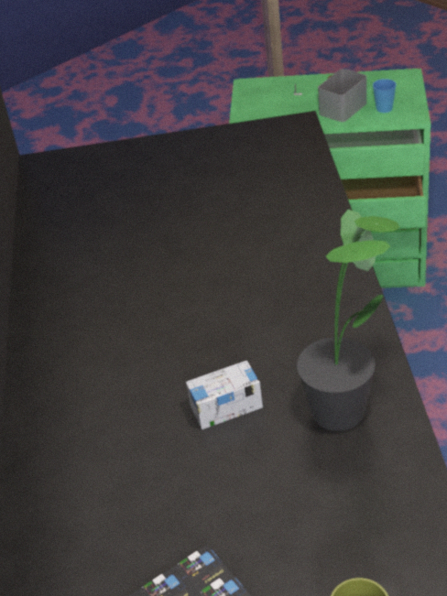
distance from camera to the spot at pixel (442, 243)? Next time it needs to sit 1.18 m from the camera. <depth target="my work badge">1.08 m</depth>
3.31 m
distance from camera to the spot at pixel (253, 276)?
2.22 m
